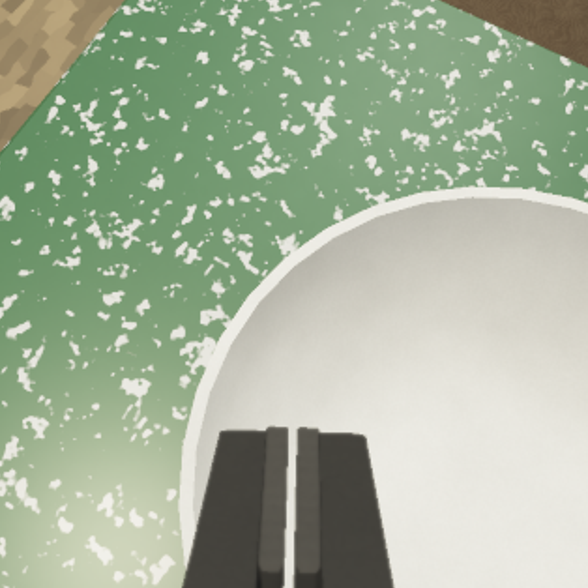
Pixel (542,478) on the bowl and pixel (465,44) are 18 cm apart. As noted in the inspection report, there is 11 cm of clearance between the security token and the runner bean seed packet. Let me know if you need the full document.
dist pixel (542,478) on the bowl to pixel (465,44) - 18 cm.
